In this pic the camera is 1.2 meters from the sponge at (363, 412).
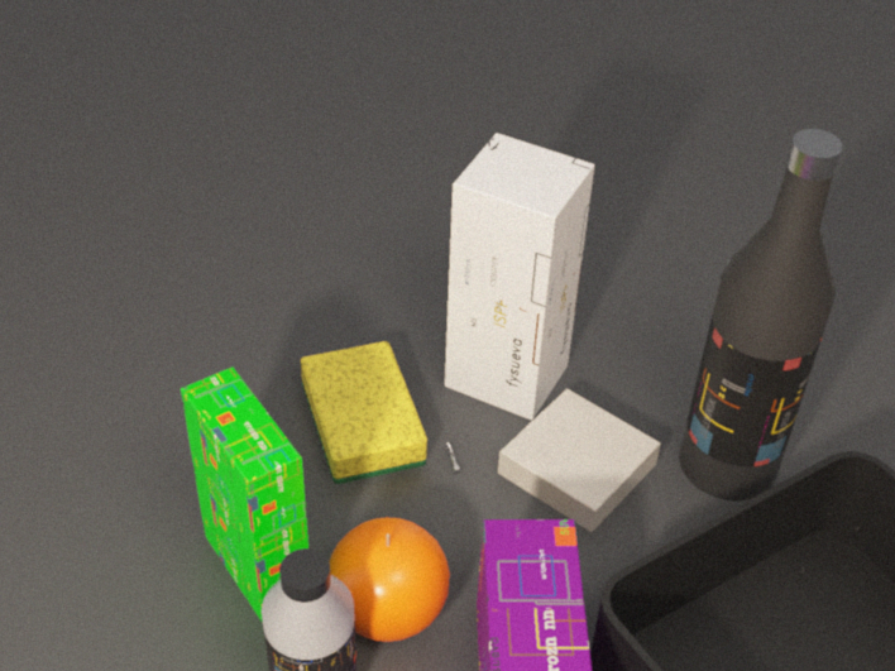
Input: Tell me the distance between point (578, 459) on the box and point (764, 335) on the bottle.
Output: Straight line: 0.215 meters.
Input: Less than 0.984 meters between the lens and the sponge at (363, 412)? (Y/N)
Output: N.
